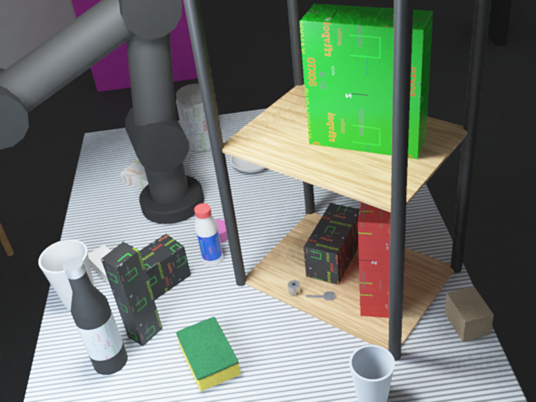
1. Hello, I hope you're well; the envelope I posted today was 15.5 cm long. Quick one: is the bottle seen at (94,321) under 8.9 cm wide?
yes
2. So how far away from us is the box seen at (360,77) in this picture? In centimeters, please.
95 cm
